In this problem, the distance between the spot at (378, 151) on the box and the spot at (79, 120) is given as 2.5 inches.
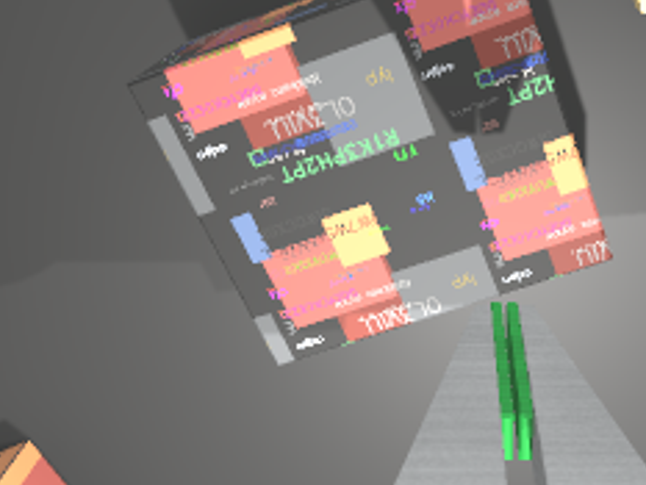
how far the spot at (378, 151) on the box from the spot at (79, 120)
It comes to 2.5 inches.
